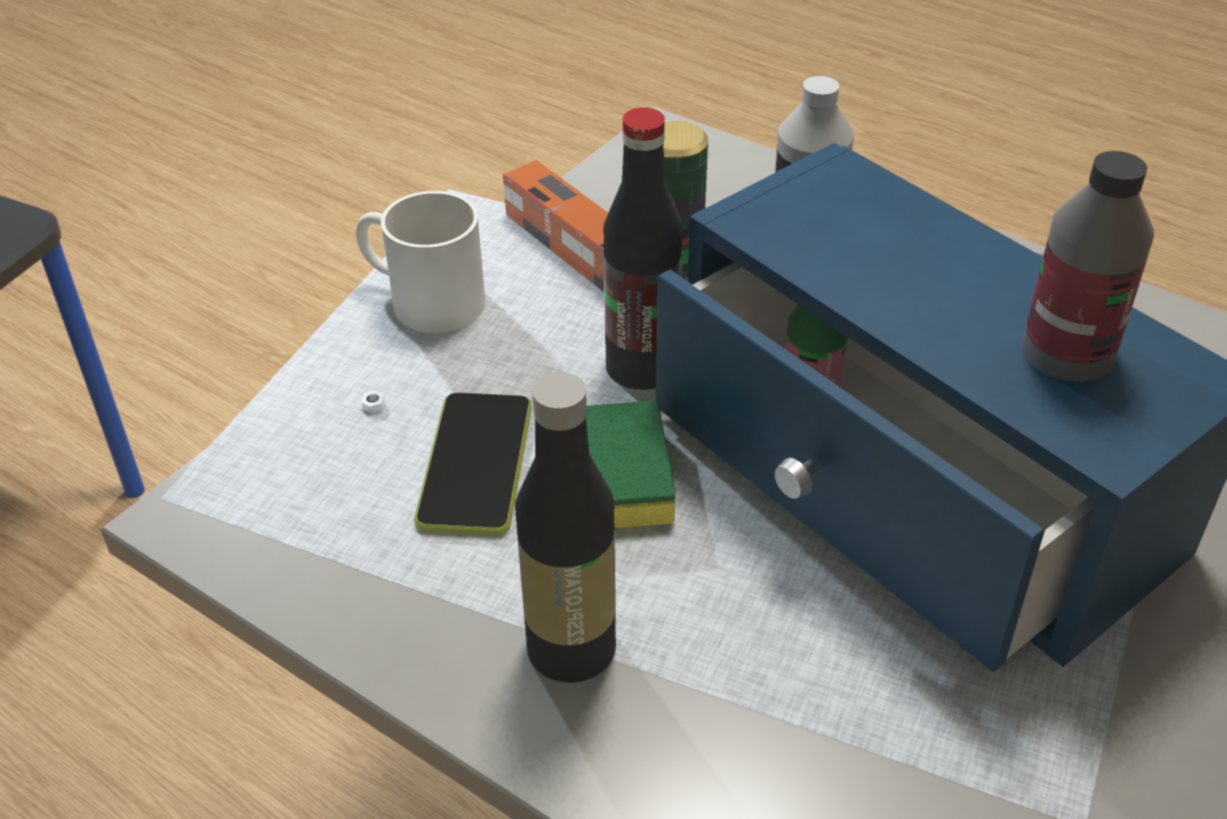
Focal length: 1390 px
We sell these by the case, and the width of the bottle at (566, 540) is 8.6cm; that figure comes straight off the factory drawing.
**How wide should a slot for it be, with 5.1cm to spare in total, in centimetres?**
13.7cm

